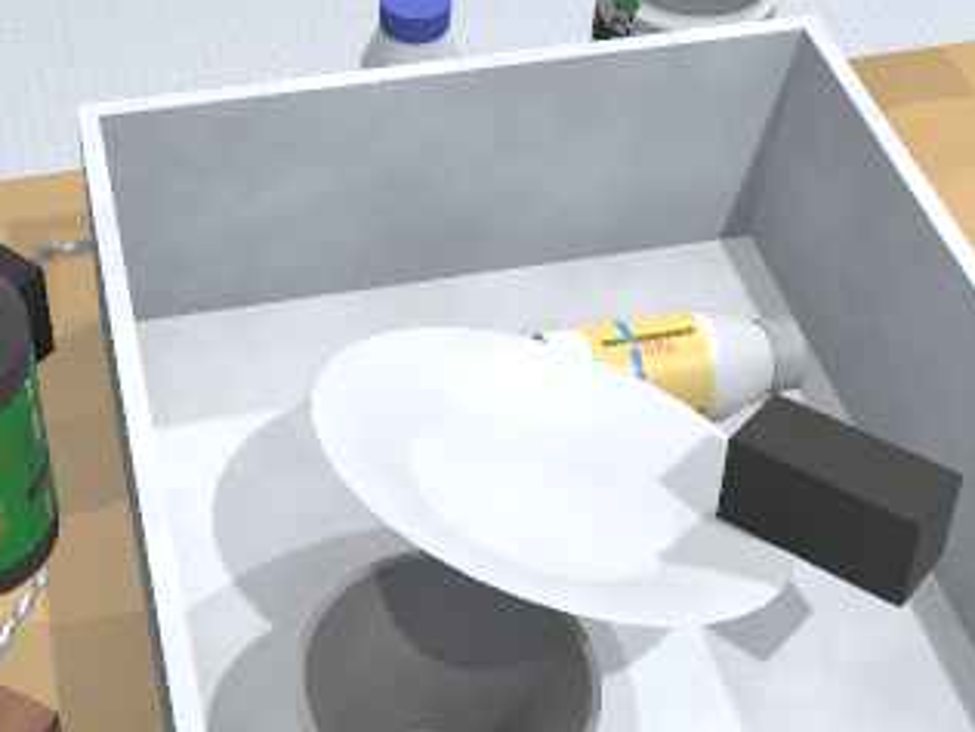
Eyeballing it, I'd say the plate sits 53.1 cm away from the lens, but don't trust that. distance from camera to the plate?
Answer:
About 58.5 cm from the camera.
